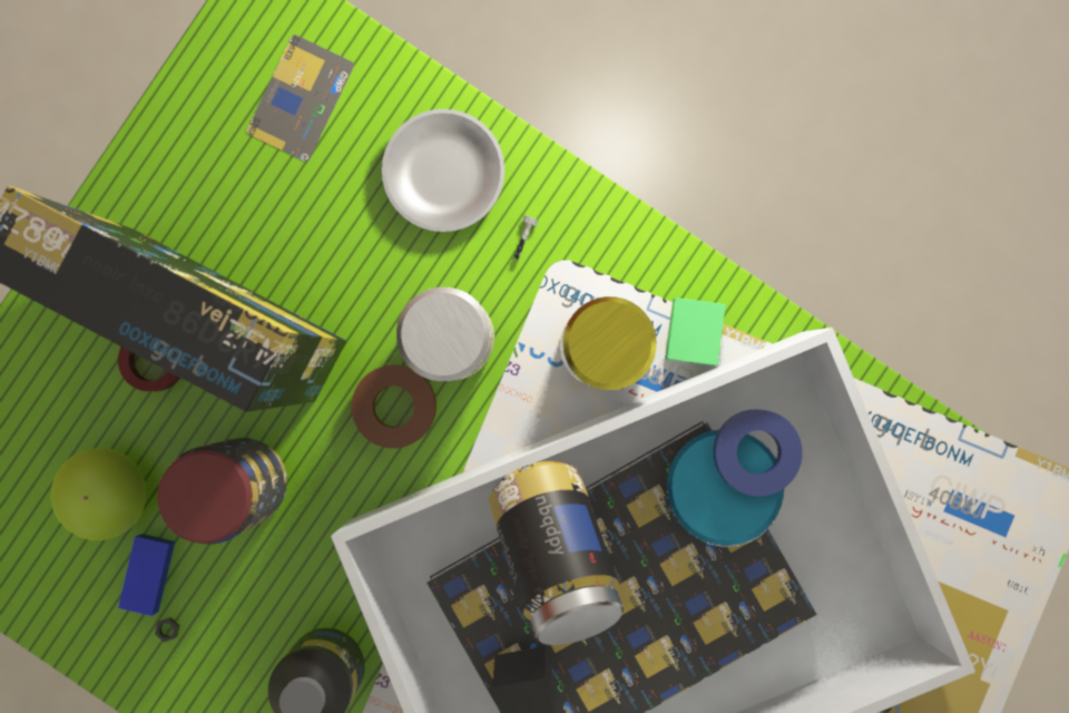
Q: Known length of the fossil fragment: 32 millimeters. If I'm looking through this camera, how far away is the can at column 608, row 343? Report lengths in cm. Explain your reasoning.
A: Actual size ~ 6.7 cm
Edges: (560, 343), (656, 343)
Apparent size = 656 - 560 = 96 px
Focal length ~ 1530 px
Depth = focal length * actual size / apparent size = 1530 * 6.7 / 96 = 106.8 cm
